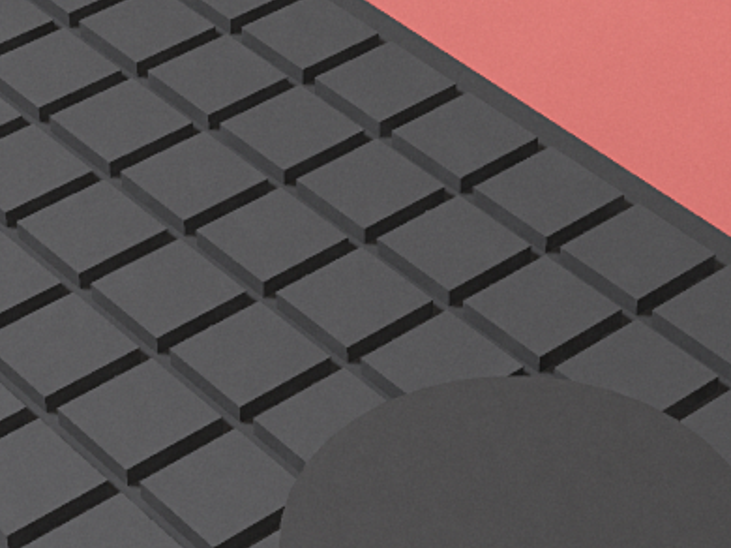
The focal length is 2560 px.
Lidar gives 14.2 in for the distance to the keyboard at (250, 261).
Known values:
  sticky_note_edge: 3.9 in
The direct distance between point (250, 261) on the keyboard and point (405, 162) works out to 1.3 in.
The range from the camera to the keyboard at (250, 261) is 14.2 in.
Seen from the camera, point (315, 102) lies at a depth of 15.4 in.
